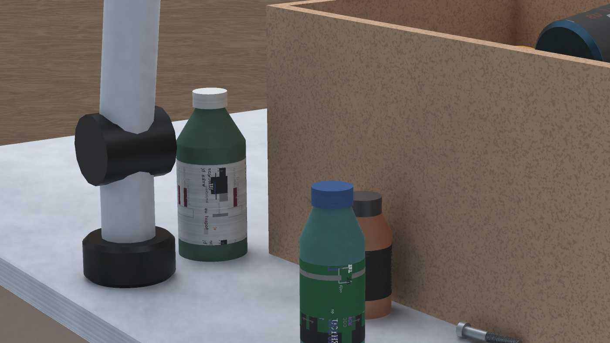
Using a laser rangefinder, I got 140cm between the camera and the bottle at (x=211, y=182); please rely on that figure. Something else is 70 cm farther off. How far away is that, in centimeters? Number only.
210

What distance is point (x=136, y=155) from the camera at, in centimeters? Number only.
132.6

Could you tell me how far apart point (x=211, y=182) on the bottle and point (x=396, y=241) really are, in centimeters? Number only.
19.6

